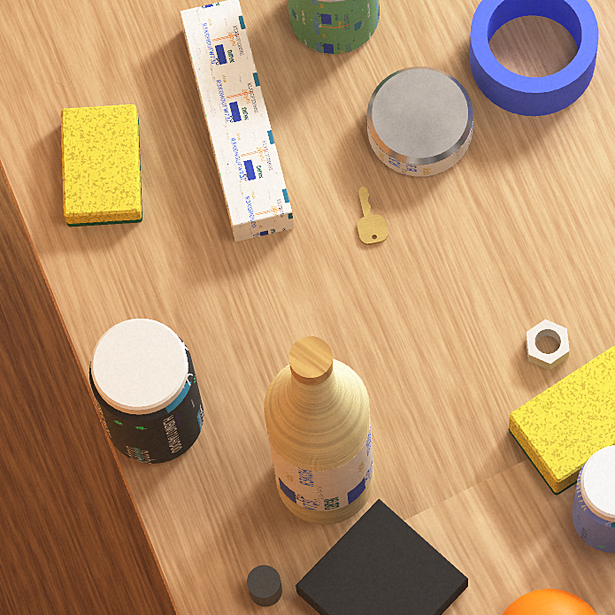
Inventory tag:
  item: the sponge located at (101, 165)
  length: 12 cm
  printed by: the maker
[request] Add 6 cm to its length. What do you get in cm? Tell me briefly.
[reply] That comes to 18 cm.
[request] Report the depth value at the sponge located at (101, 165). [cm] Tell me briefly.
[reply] Seen from the camera, the sponge located at (101, 165) lies at a depth of 301 cm.
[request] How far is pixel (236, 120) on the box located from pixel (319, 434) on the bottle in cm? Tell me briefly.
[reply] Straight-line distance, pixel (236, 120) on the box to pixel (319, 434) on the bottle: 45 cm.
